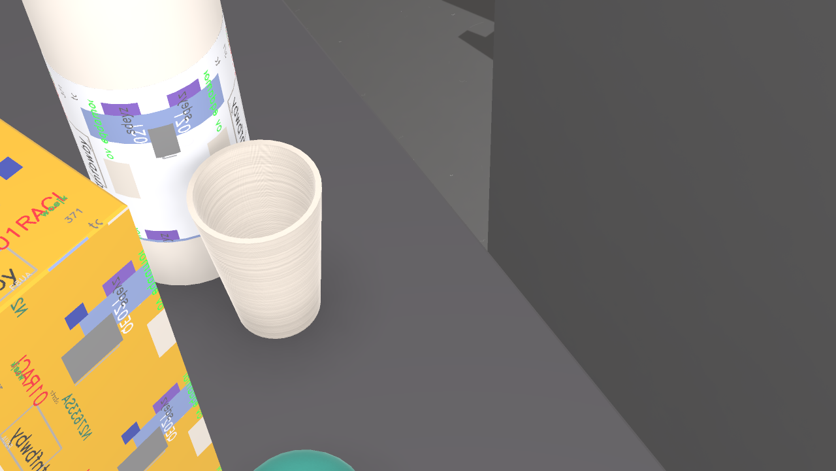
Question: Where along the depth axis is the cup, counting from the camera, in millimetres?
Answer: Around 622 mm

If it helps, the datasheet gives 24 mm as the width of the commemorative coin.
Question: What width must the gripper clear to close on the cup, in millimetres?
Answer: Around 60 mm

